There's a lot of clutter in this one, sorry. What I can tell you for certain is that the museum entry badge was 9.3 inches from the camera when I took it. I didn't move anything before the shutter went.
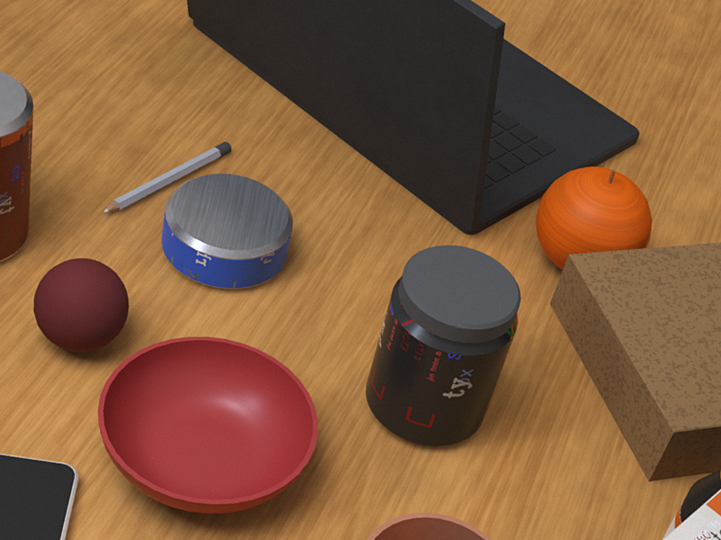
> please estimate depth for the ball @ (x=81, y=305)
32.6 inches
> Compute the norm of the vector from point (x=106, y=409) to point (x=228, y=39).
16.3 inches
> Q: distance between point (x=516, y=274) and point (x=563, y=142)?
6.1 inches
